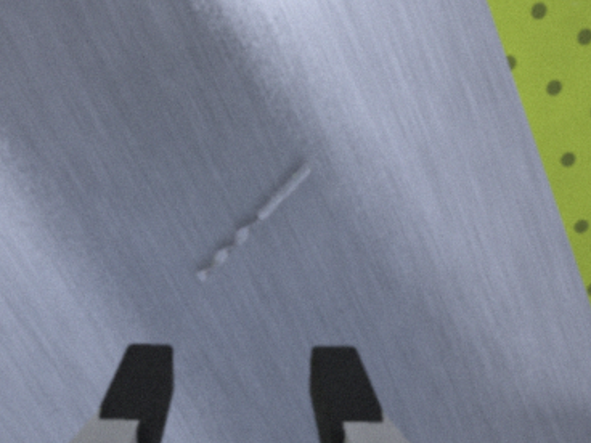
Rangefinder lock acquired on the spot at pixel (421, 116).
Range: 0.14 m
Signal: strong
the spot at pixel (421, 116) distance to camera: 0.14 m
